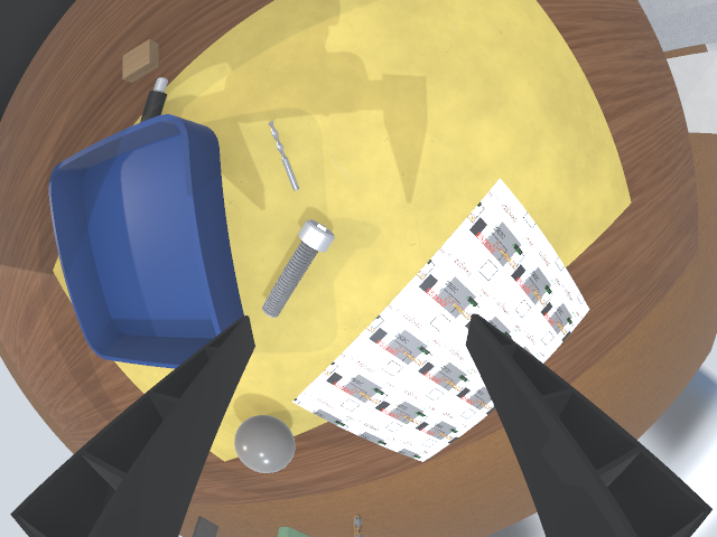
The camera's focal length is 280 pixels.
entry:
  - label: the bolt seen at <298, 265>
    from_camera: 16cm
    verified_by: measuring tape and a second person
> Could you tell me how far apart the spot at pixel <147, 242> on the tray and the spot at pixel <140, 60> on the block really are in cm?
13.6
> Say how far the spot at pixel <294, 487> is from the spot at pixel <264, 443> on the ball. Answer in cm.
16.1
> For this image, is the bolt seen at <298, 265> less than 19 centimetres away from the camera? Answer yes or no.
Yes
